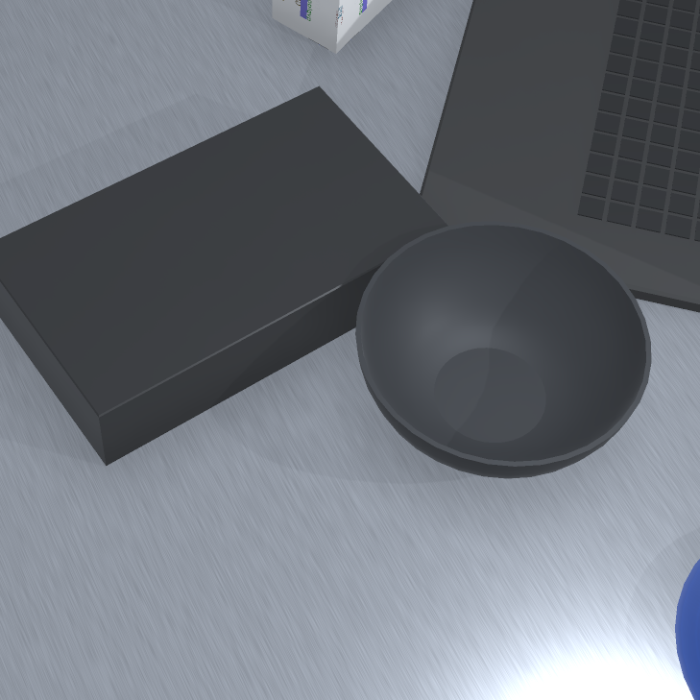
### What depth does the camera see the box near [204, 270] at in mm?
889 millimeters.

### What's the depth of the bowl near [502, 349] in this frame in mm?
931 millimeters.

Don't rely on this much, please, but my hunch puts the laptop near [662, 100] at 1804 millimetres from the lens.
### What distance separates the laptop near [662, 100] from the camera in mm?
1044 millimeters.

